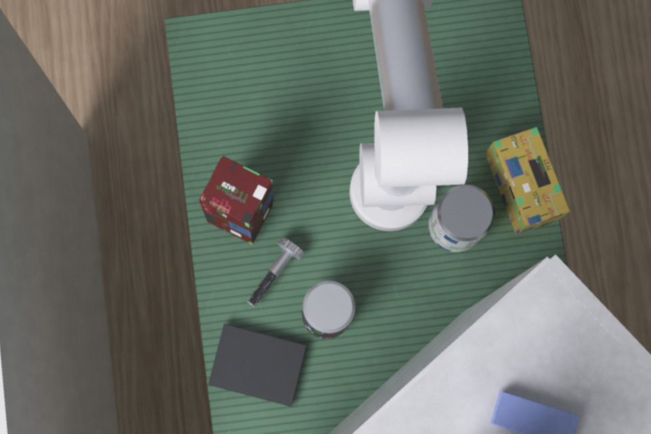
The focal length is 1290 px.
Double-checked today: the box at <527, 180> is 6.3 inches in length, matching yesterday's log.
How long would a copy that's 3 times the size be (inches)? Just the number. 18.9
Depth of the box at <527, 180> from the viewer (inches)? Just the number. 86.2
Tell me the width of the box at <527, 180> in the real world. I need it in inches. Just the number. 4.1
